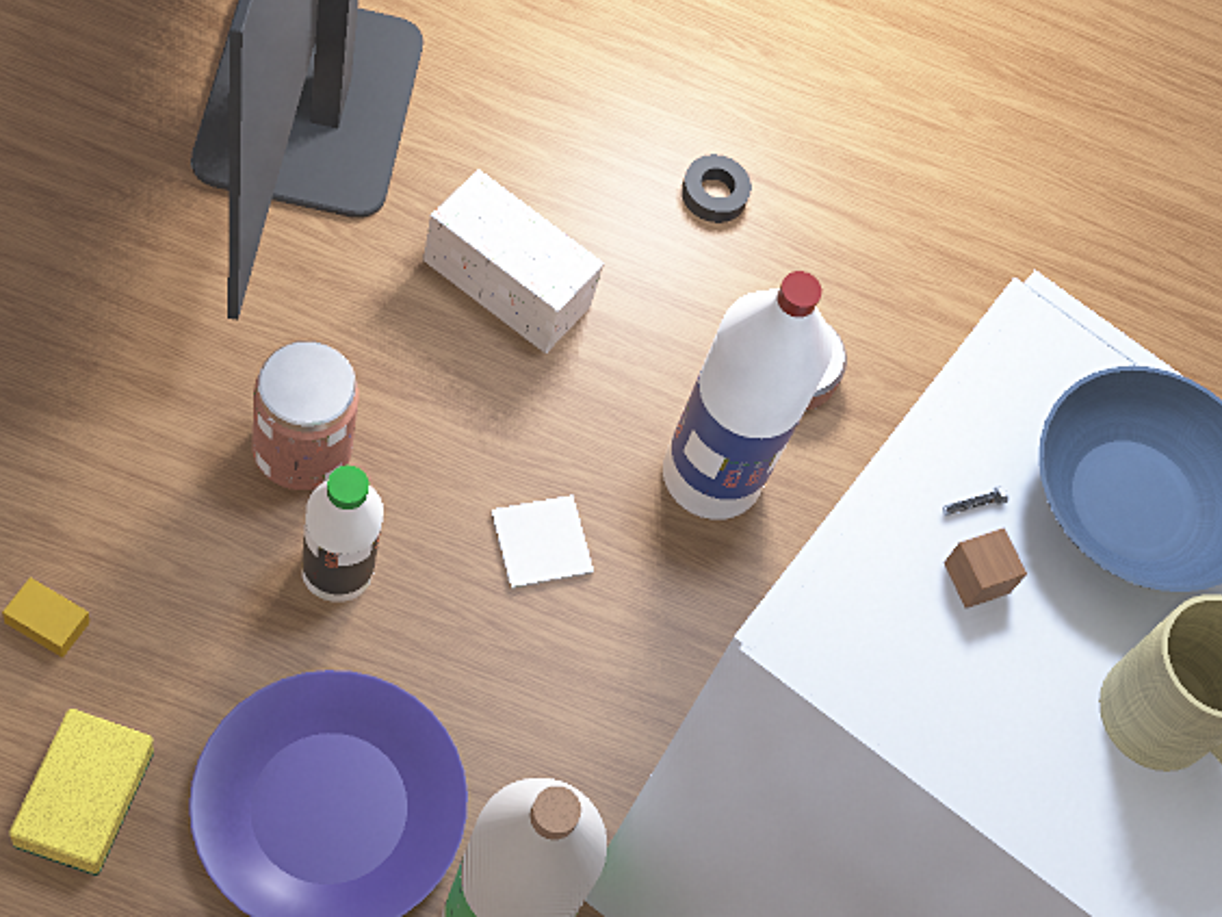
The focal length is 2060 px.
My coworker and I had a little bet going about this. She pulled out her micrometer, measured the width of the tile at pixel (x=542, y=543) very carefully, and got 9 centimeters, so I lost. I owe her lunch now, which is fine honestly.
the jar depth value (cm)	208
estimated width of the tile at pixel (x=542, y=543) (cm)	9
